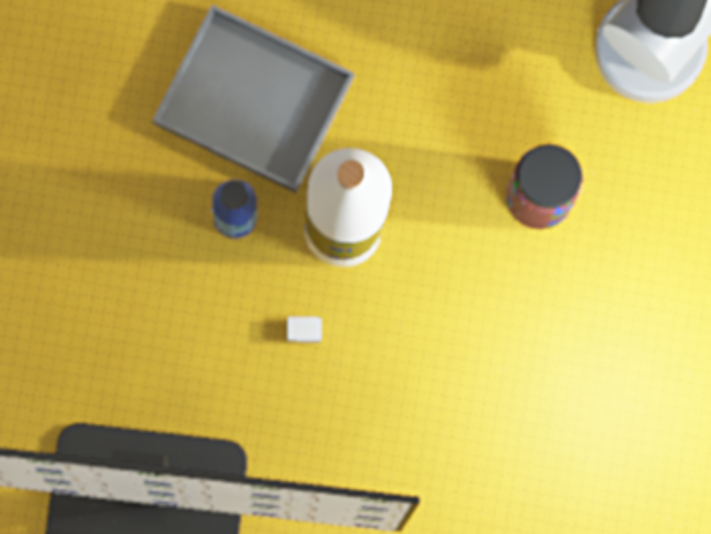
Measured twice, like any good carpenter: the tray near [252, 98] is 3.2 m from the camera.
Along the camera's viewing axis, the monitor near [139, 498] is 3 m out.
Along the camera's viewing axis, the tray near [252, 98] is 3.2 m out.
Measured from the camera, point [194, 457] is 3.1 m away.
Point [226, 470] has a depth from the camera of 3.1 m.
